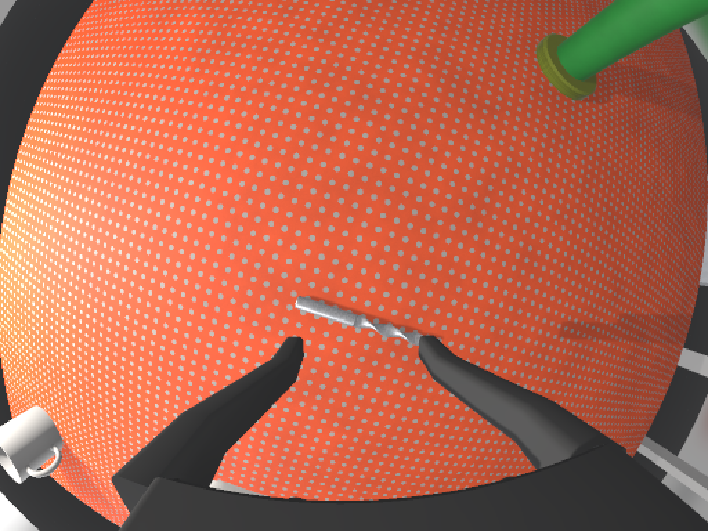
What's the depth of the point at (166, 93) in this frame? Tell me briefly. It's roughly 22.9 centimetres from the lens.
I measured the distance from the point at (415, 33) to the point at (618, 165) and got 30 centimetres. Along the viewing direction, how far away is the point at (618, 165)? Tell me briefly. It's 26.2 centimetres away.
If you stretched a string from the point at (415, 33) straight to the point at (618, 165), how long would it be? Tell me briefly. You said it's 30 centimetres.
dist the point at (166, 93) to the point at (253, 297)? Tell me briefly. 23.2 centimetres
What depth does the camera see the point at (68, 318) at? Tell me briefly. The camera is 23.8 centimetres from the point at (68, 318).
